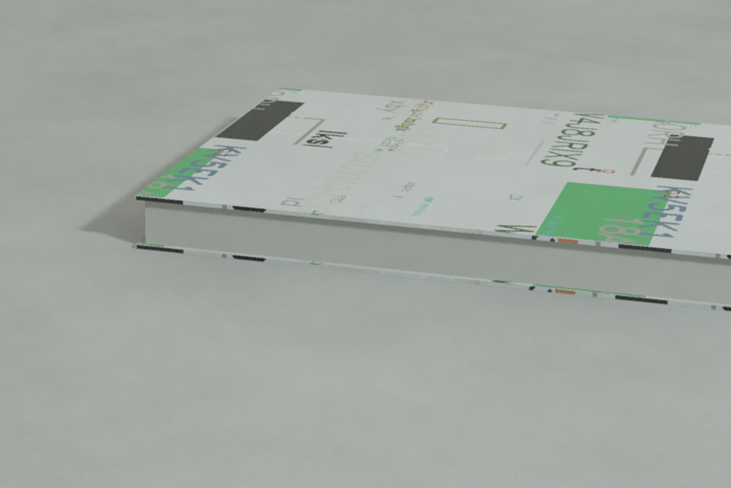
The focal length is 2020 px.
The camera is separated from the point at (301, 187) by 0.482 m.
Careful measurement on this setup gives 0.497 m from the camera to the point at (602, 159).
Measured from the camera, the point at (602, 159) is 0.497 m away.
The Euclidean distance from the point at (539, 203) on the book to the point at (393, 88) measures 0.166 m.
